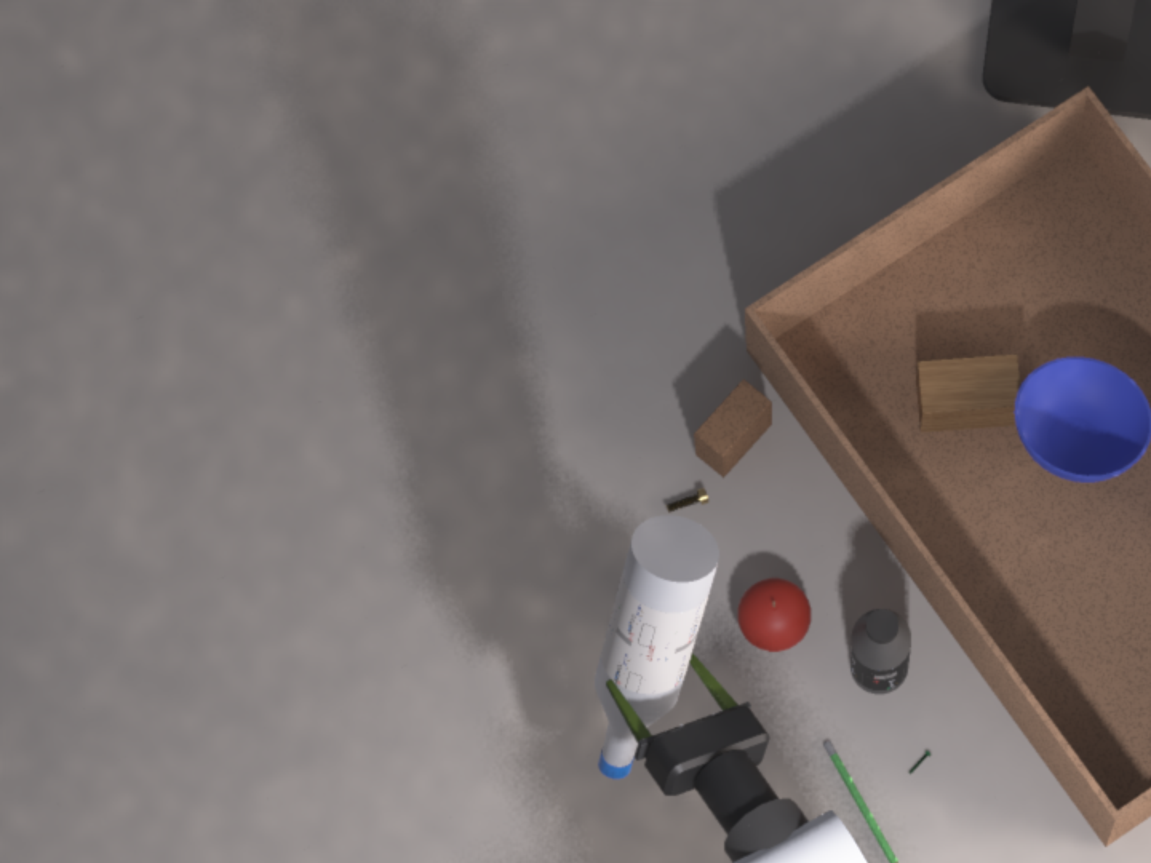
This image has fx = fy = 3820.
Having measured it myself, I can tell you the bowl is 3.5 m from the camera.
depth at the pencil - 3.43 m
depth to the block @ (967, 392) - 3.48 m
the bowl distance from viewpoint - 3.5 m
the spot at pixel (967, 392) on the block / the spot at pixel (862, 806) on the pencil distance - 0.39 m
